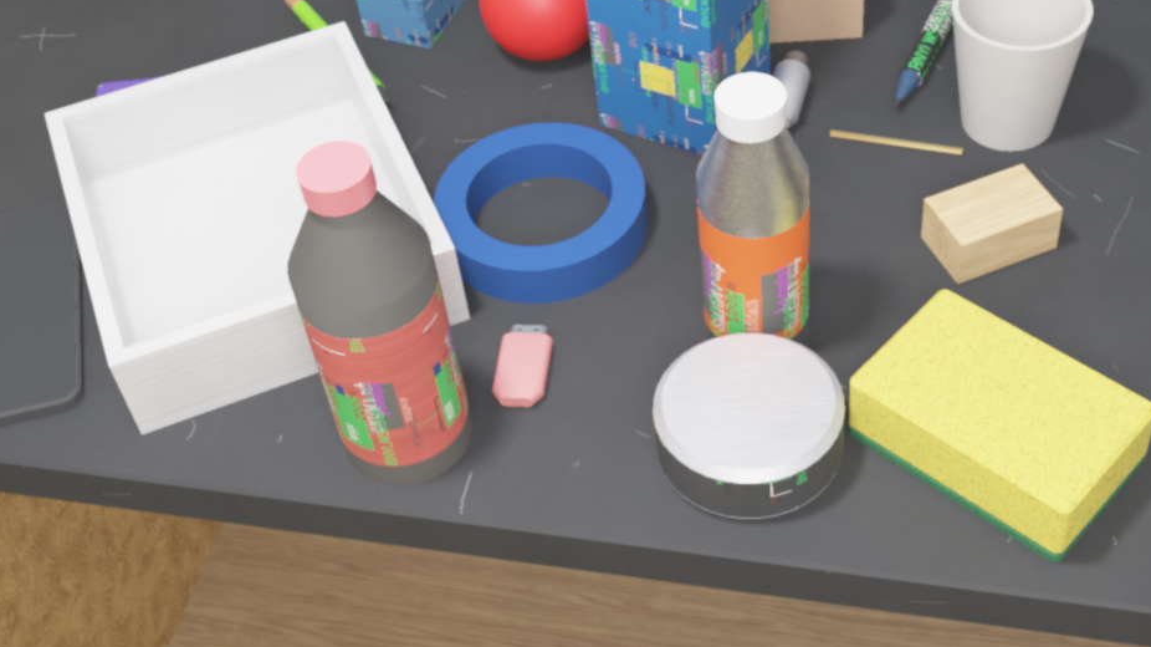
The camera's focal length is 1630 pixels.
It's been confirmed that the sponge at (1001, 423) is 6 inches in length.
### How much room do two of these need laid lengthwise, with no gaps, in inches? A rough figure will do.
That comes to 12 inches.

